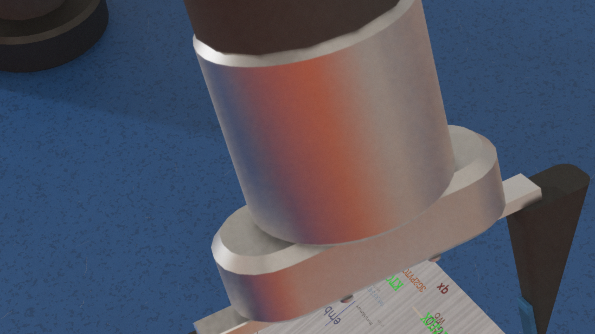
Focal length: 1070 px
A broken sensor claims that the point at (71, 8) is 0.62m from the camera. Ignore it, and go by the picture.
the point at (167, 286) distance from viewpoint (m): 0.677
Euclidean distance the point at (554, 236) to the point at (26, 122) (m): 0.495
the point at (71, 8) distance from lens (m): 0.827
